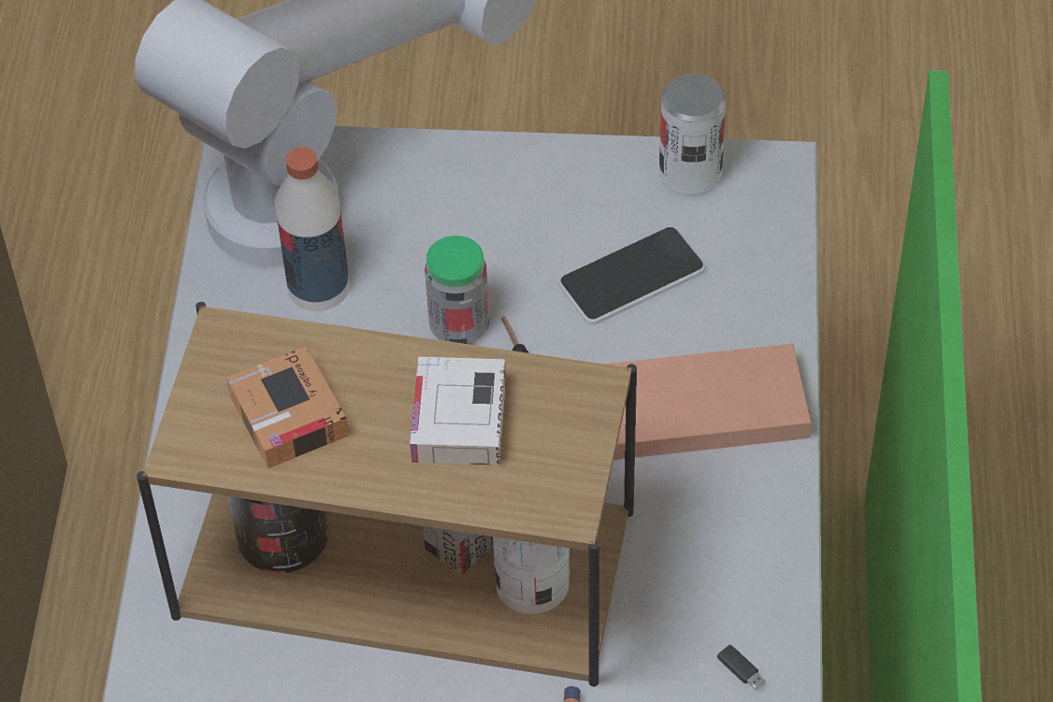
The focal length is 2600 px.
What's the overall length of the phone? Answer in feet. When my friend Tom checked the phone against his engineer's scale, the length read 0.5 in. About 0.5 ft, going by the photo. Is 0.5 in a typo?
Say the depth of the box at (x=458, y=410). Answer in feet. 7.3 ft
